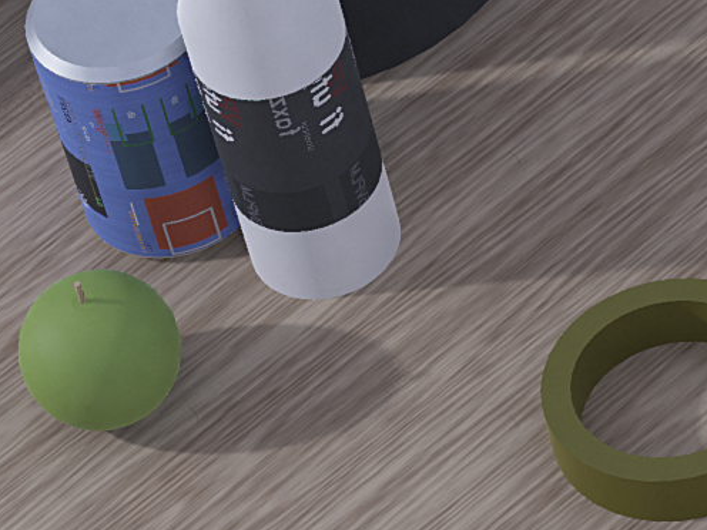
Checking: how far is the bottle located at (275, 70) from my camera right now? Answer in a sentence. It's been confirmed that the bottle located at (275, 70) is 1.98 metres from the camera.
It's 1.98 metres away.
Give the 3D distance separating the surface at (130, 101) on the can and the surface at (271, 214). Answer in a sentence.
I get 0.07 metres.
